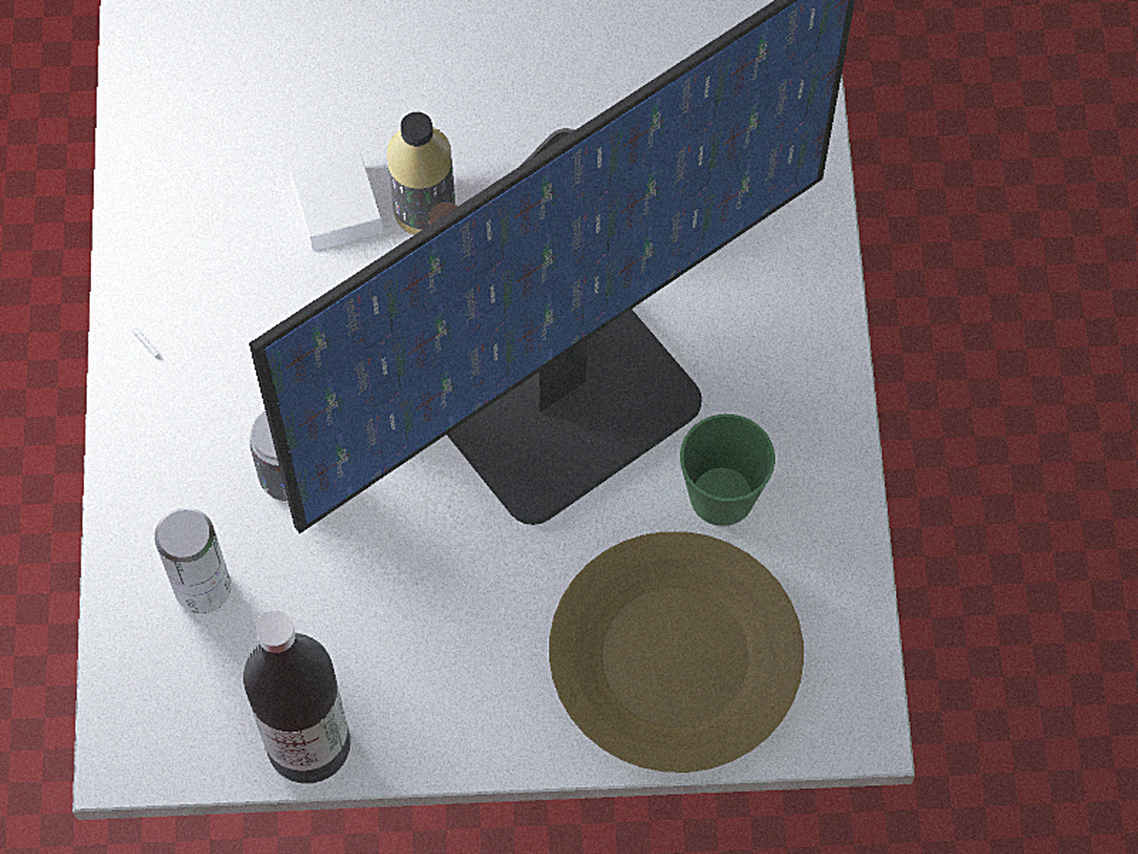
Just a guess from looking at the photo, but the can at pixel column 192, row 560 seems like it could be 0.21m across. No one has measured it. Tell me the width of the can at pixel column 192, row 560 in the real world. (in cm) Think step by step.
Distance from the camera ≈ 230.2 cm
Edge pixels: (165, 569), (221, 550)
Span in the image = √((221 − 165)² + (569 − 550)²) = 59 px
Focal length ≈ 2610 px
Actual span = distance from the camera × span in the image ÷ focal length = 230.2 × 59 ÷ 2610 = 5.2 cm
